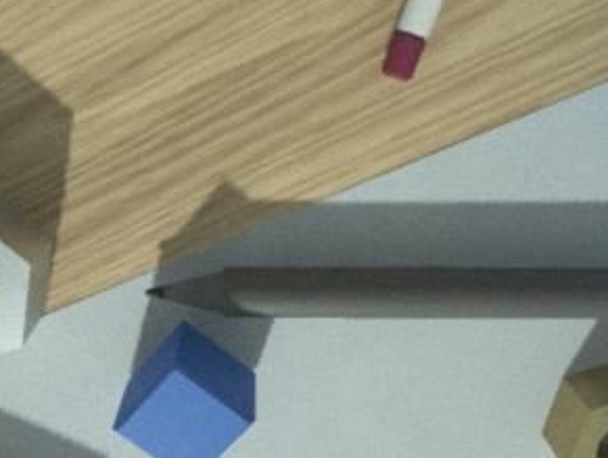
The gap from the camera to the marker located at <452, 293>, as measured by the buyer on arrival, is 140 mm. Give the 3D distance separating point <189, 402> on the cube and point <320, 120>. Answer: 61 mm.
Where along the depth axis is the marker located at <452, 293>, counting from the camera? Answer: 140 mm.
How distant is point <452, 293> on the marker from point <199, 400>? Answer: 54 mm.
